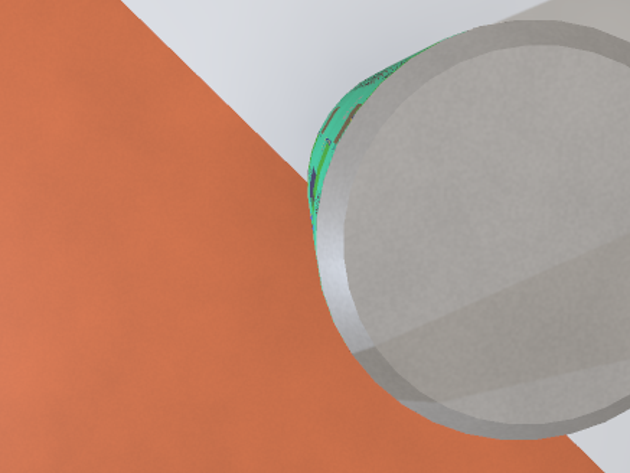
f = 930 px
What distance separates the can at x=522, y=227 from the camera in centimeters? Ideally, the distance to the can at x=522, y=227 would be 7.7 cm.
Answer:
About 14.1 cm.
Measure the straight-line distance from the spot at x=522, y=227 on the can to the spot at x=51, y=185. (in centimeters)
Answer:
About 16 cm.
